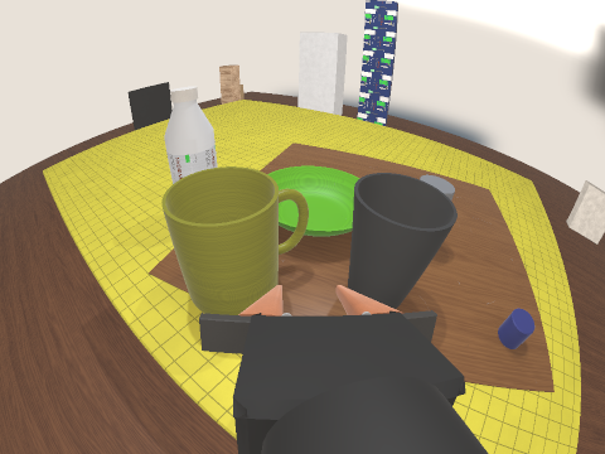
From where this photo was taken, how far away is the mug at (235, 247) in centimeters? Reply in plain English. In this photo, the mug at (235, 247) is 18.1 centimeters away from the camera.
It's 18.1 centimeters, as stated.
